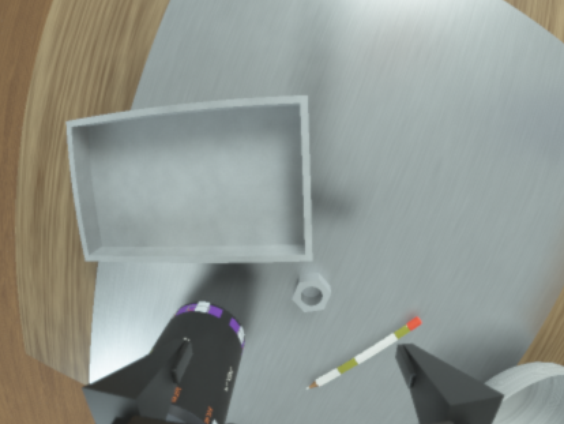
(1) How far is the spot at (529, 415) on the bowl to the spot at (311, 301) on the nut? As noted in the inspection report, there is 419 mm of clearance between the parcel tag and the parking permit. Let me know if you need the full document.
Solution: approximately 311 mm
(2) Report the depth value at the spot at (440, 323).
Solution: approximately 266 mm
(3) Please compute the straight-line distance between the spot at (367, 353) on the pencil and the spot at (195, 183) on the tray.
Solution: approximately 196 mm
